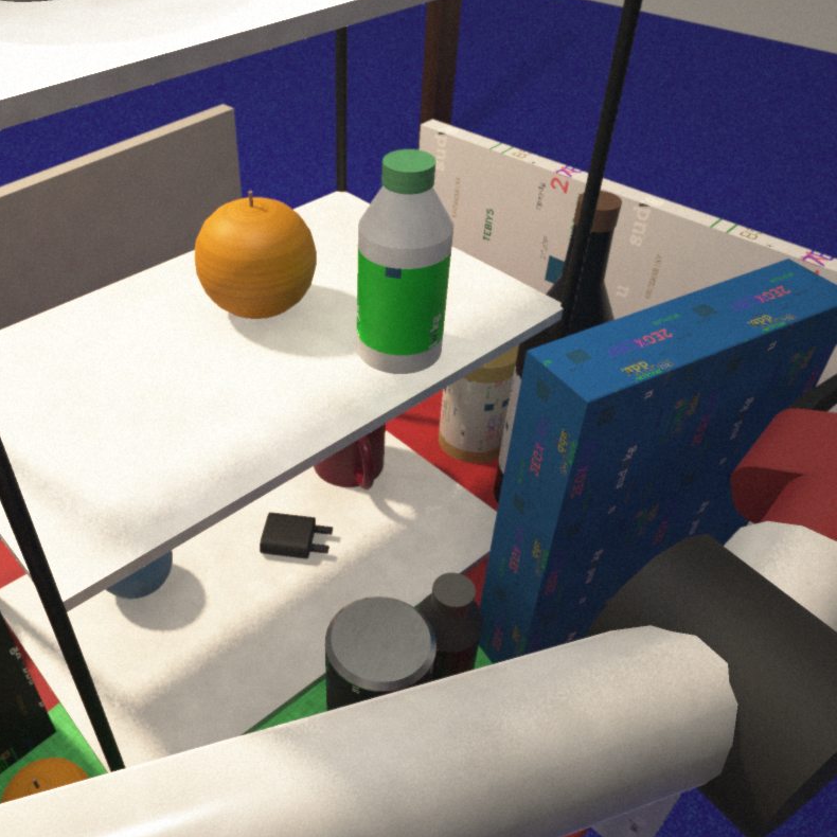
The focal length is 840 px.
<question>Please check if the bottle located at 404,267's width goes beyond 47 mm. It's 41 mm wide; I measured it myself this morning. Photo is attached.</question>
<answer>No.</answer>
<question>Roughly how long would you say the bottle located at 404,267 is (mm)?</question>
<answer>About 102 mm.</answer>
